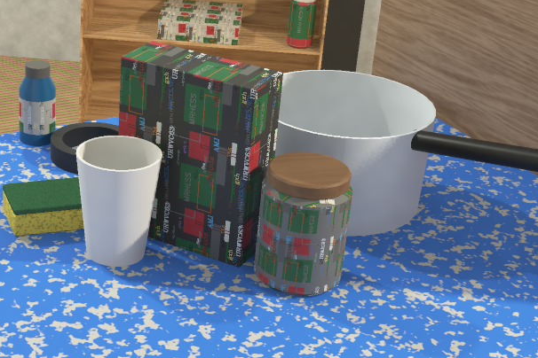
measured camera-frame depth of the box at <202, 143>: 115 cm
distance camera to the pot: 121 cm
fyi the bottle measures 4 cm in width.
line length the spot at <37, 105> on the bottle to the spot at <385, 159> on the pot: 40 cm
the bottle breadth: 4 cm
